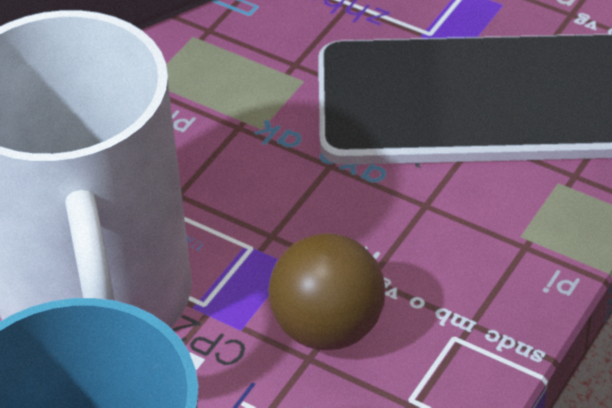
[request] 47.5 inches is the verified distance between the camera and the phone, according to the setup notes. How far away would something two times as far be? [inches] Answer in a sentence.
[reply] It works out to 95 inches.
